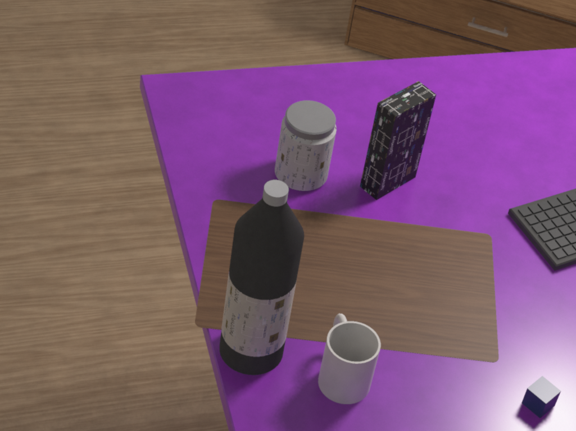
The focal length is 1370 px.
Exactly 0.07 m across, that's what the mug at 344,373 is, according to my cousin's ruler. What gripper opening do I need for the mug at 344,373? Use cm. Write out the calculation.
Physical size = 7.0 cm (your figure)
No estimate is needed, so the answer is 7.0 cm.
